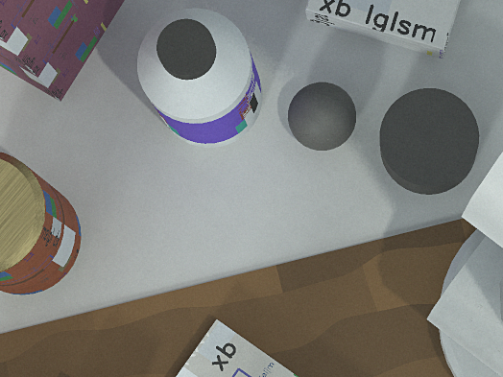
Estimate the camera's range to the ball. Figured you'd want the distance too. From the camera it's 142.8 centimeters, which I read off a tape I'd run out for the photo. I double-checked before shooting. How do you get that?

Depth ≈ 142.8 cm (given)
No estimate is needed, so the answer is 142.8 cm.
